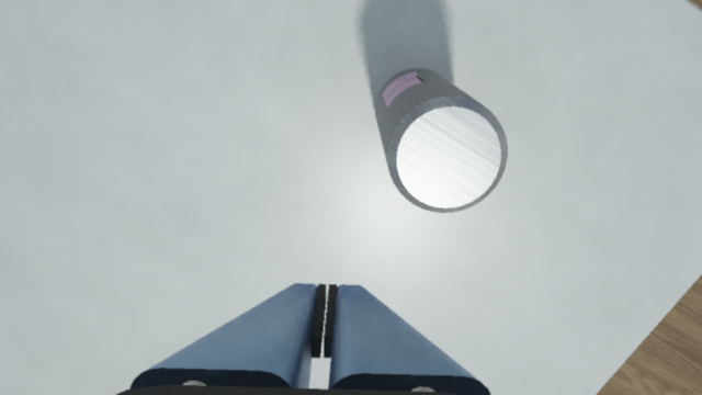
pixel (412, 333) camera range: 11 cm
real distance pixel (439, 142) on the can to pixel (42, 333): 35 cm
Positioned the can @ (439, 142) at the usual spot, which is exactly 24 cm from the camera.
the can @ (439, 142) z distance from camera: 24 cm
